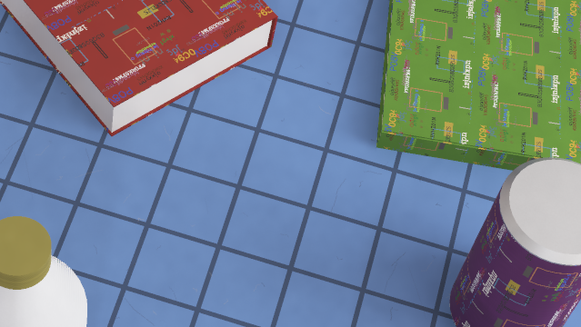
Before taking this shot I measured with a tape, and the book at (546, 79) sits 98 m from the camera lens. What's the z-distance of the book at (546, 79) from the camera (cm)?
98 m can't be right. It looks like about 97.5 centimetres.
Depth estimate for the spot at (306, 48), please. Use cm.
Approximately 98.4 centimetres.
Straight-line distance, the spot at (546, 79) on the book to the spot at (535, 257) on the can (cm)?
That's roughly 22 centimetres.
